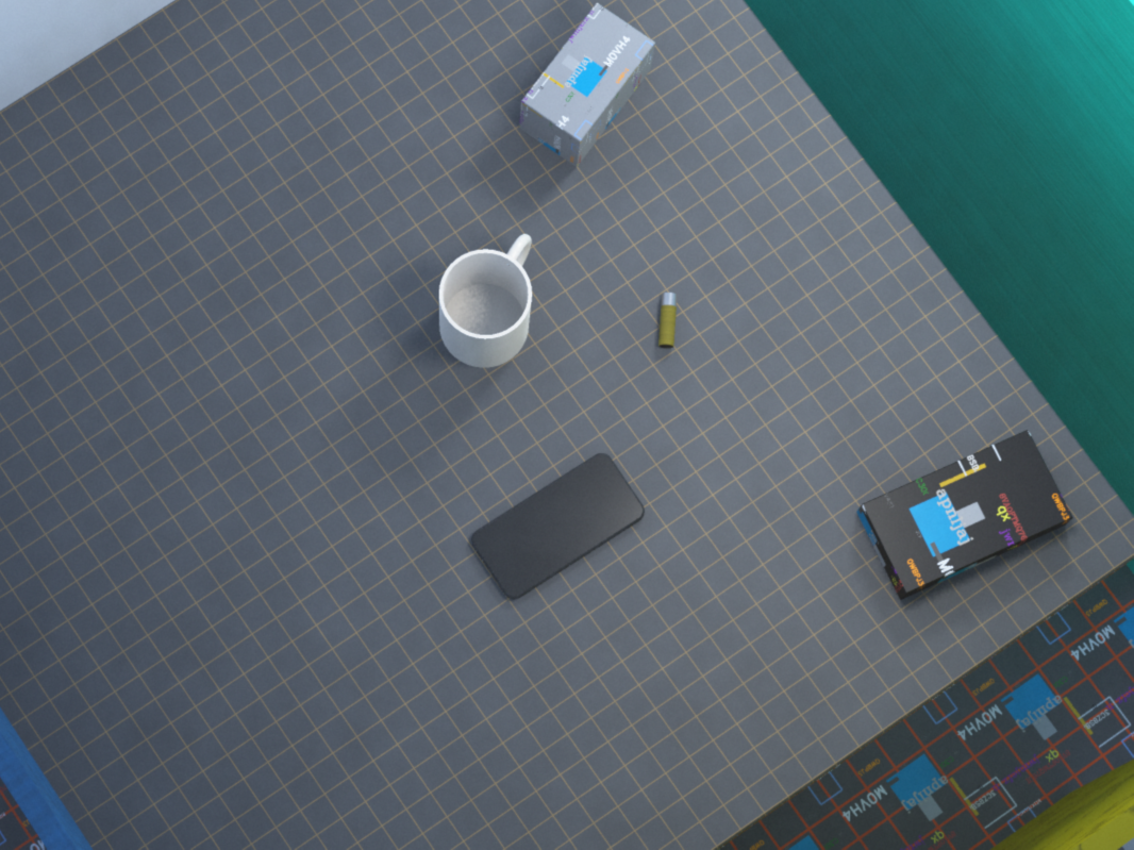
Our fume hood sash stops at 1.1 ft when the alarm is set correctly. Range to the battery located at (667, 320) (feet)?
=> It's roughly 8.7 ft from the lens.
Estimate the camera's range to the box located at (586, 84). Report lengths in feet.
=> Roughly 8.7 ft from the viewpoint.
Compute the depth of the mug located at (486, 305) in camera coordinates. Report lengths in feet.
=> It's roughly 8.8 ft from the lens.
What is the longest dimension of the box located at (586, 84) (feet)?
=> 0.4 ft, roughly.
